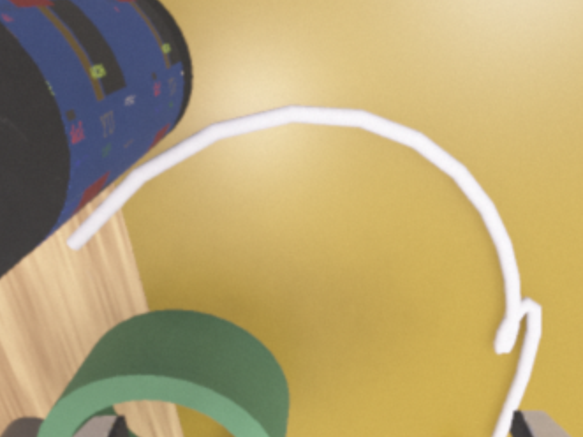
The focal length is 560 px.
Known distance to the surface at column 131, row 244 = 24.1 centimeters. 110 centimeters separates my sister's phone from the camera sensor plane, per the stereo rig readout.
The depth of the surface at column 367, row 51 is 20.6 centimeters.
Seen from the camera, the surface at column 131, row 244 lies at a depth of 24.1 centimeters.
